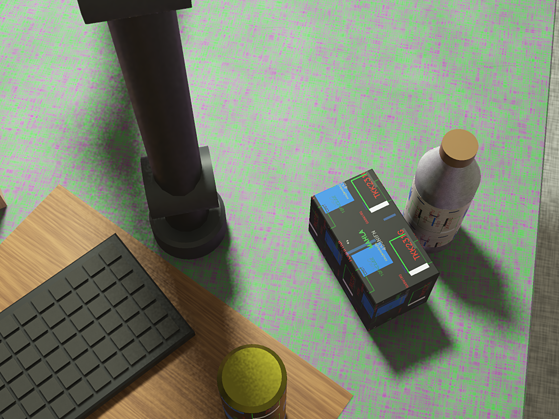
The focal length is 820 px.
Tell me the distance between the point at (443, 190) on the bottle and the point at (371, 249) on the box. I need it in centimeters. 8.3 cm
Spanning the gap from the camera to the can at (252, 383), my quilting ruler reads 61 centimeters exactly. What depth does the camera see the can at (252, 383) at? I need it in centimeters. 61 cm
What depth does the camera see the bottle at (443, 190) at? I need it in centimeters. 69.8 cm
